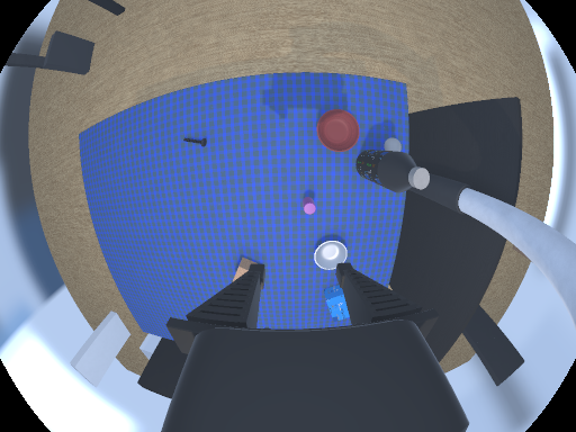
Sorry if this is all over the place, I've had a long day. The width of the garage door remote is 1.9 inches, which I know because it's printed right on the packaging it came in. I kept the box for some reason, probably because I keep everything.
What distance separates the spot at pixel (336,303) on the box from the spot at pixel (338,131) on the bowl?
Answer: 16.9 inches.
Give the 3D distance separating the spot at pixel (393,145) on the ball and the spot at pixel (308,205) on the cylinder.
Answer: 8.8 inches.
